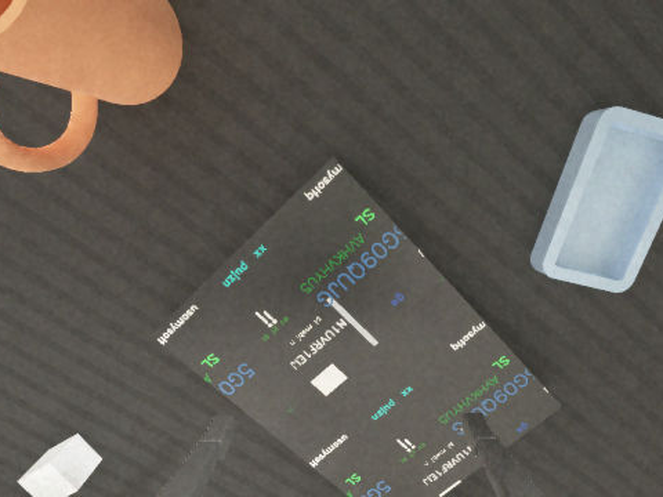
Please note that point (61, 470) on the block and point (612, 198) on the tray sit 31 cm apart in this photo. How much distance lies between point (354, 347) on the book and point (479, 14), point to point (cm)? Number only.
16
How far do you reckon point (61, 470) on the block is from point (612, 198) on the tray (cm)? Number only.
31
